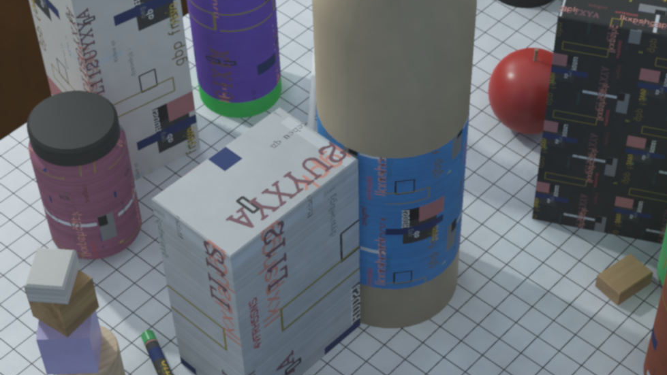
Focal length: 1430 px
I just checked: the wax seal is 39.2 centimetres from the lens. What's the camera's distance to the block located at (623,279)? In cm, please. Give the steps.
True size ≈ 3.3 cm
Opposite edges: (603, 293), (644, 265)
Size in the image = sqrt((644 - 603)^2 + (293 - 265)^2) = 50 px
Distance from the camera = focal length * true size / size in the image = 1430 * 3.3 / 50 = 94.4 cm
